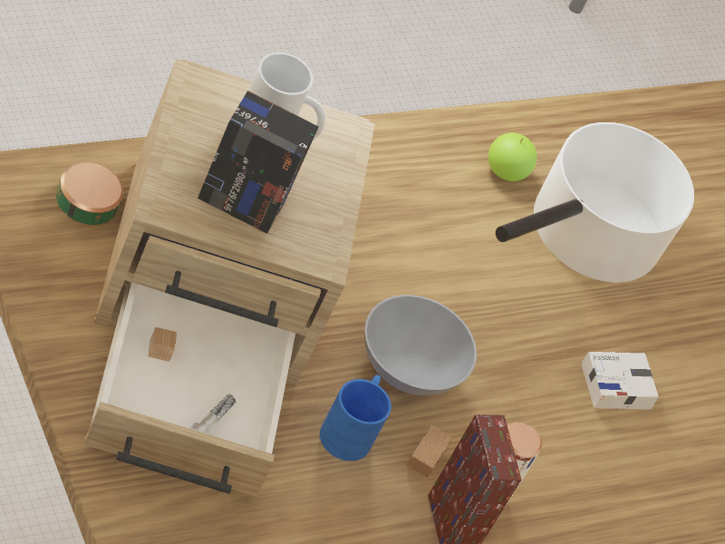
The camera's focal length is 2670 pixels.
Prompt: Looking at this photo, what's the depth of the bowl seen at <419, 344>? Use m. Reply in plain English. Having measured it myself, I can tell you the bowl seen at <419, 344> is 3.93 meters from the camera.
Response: The camera is separated from the bowl seen at <419, 344> by 3.93 meters.

